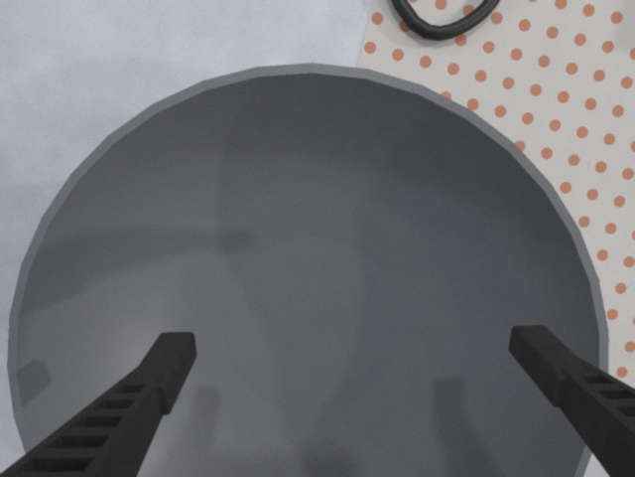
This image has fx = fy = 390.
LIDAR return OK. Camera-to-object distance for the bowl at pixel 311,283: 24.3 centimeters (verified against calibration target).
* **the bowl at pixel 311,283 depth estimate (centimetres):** 24.3
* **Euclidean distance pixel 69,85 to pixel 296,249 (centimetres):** 17.1
